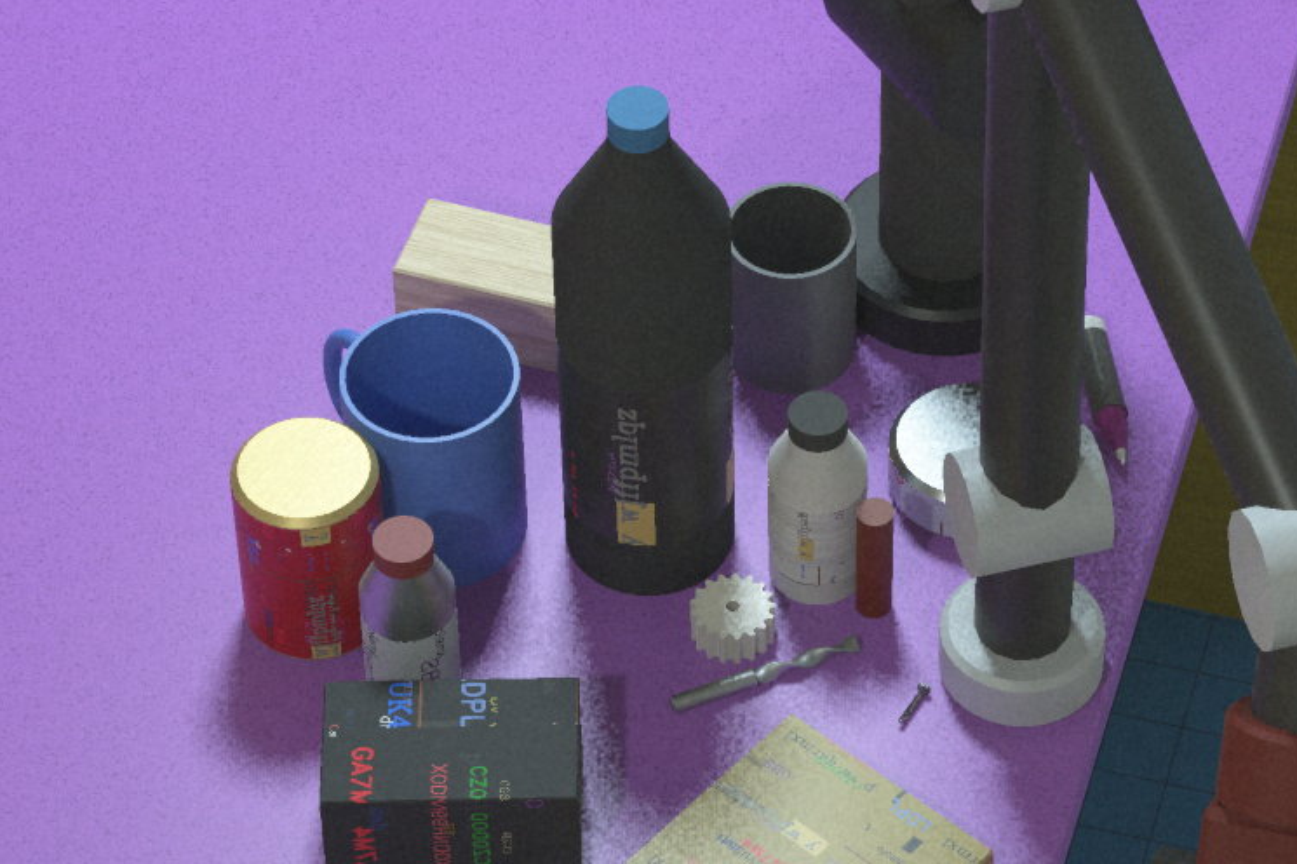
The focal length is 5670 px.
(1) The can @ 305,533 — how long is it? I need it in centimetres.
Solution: I'd put the can @ 305,533 at 13cm.
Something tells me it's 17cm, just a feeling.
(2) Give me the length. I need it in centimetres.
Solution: I'd put the can @ 305,533 at 13cm.
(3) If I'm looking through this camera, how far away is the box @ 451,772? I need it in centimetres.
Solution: Looks like 274cm.
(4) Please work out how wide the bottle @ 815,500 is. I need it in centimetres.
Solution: That'd be about 5cm.
